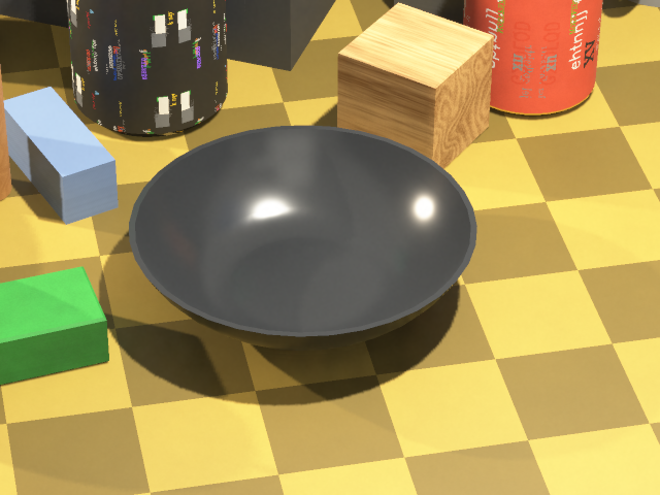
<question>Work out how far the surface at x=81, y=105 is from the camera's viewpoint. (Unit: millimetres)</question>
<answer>1259</answer>
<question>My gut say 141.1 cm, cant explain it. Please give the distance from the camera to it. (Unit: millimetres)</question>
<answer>1259</answer>
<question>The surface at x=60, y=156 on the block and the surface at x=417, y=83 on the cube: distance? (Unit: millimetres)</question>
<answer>184</answer>
